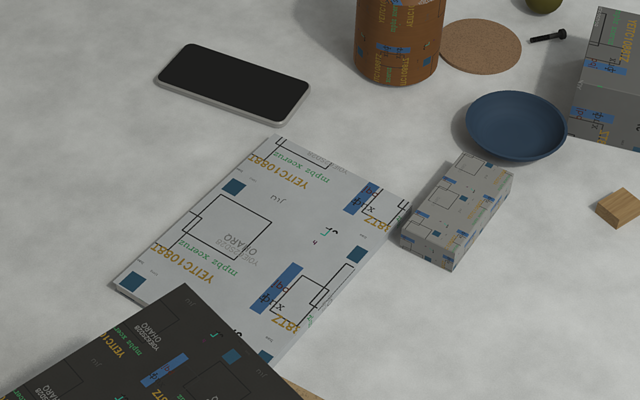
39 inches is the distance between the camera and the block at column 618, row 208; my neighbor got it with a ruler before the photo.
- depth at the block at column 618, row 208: 39 inches
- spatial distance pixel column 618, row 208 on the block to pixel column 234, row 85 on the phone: 15.5 inches
